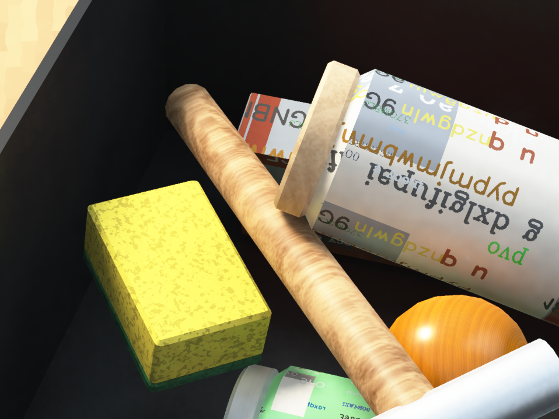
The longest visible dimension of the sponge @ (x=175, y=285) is 92 mm.
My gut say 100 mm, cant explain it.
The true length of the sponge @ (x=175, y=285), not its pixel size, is 92 mm.
